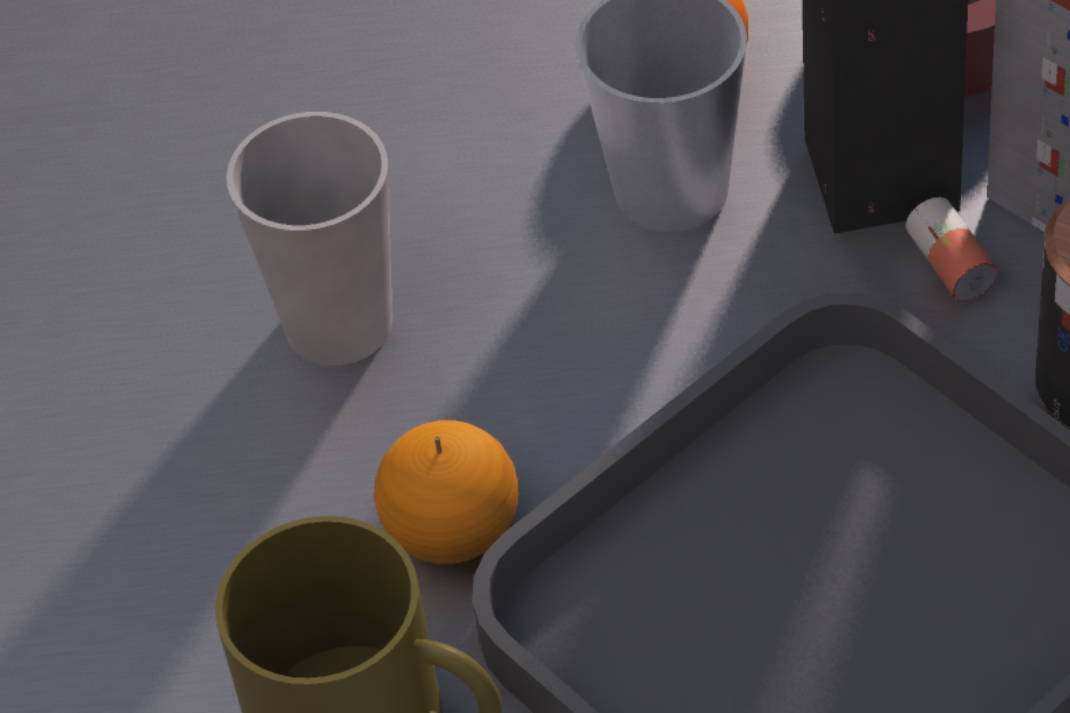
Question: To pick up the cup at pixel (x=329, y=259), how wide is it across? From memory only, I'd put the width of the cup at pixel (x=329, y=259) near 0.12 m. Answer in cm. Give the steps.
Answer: Depth ≈ 142.4 cm
Edge pixels: (249, 241), (389, 236)
Apparent size = sqrt((389 - 249)^2 + (241 - 236)^2) = 140 px
Focal length ≈ 3020 px
Physical size = depth * apparent size / focal length = 142.4 * 140 / 3020 = 6.6 cm
